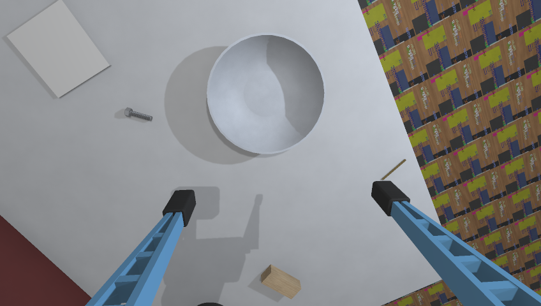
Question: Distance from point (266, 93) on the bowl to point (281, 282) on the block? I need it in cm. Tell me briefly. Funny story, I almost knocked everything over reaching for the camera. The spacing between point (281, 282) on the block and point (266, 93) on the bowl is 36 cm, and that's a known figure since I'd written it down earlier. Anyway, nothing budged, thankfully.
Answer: I get 36 cm.

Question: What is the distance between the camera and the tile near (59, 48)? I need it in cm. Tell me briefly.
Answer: The camera is 35.6 cm from the tile near (59, 48).

